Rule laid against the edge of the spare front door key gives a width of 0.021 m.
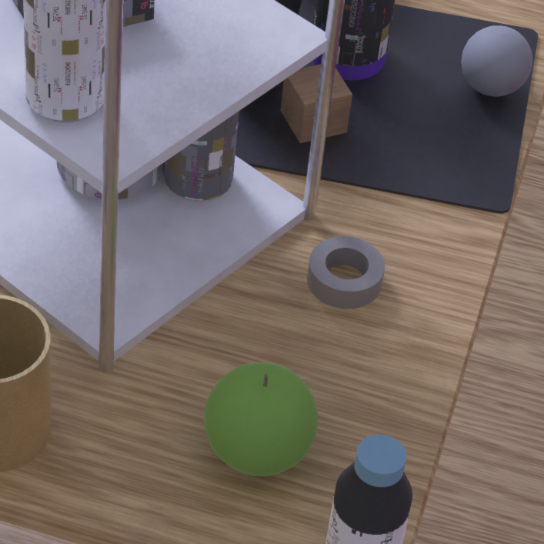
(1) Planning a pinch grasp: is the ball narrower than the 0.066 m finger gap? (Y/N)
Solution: Y
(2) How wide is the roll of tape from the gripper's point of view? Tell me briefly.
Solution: It measures about 0.054 m.
